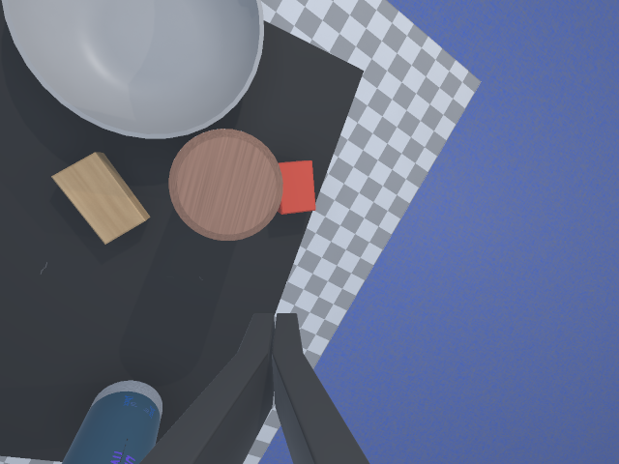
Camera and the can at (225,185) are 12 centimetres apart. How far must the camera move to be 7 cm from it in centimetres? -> 5
